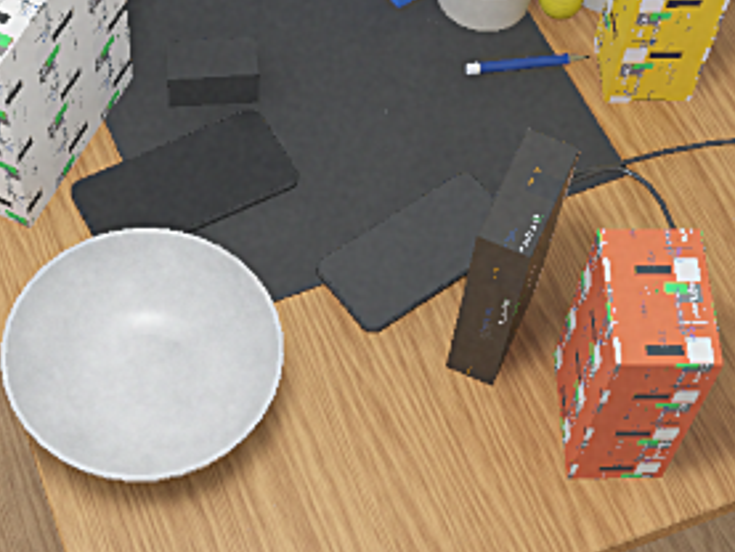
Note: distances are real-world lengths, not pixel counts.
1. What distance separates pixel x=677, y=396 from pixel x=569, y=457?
Somewhere around 4.9 in.
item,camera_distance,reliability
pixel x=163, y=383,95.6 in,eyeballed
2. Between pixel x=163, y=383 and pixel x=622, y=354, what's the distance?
About 13.1 in.
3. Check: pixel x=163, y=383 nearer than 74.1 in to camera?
Yes
